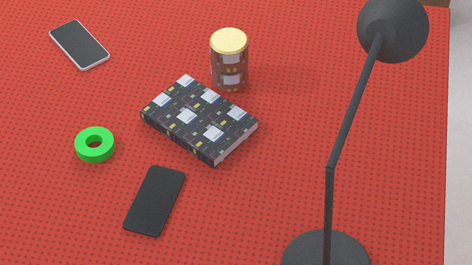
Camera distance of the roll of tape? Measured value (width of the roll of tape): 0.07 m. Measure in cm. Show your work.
True span ≈ 7.0 cm (given)
Opposite edges: (75, 149), (113, 140)
Span in pixels = √((113 - 75)² + (149 - 140)²) = 39 px
Focal length ≈ 810 px
Depth = focal length × true span / span in pixels = 810 × 7.0 / 39 = 145.4 cm
